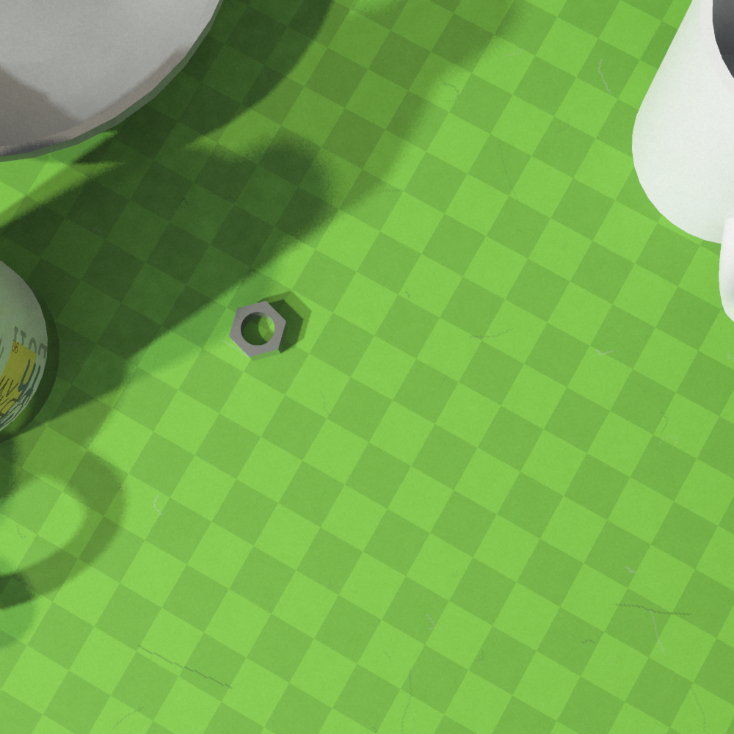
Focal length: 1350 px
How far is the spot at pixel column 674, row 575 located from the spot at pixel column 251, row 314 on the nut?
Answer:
Estimated: 15.4 cm.
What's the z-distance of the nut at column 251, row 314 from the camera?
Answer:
I'd estimate 42.4 cm.
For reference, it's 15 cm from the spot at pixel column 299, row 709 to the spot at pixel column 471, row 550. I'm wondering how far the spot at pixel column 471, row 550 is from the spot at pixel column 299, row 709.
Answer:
According to the information above, 15 cm.
